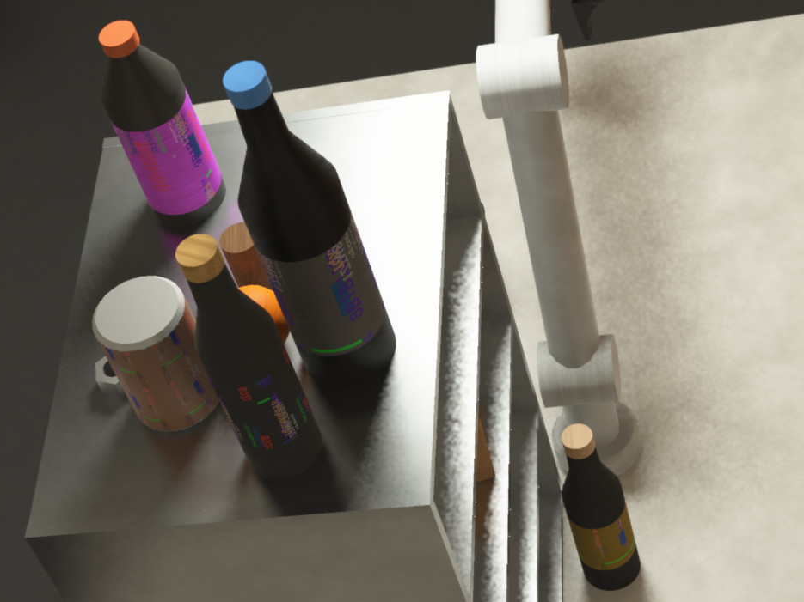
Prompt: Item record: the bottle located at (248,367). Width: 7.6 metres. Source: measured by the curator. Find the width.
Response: That 7.6 metres doesn't fit this picture. I'd estimate 0.06 metres.

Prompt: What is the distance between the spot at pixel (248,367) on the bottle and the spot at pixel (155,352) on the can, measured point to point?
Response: ~0.11 metres

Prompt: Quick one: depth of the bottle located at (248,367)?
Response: I'd estimate 1.44 metres.

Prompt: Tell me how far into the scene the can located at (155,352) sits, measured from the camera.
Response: 1.52 metres, roughly.

